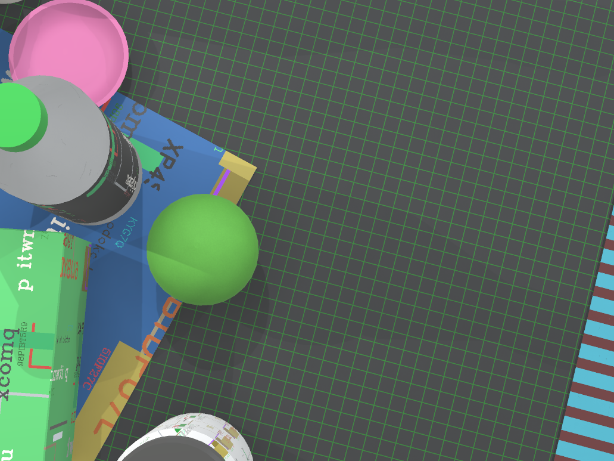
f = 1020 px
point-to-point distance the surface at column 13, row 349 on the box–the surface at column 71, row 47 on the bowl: 20 centimeters
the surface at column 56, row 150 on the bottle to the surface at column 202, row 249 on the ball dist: 12 centimeters
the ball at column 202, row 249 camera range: 58 centimeters
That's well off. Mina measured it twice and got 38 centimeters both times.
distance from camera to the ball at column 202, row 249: 38 centimeters
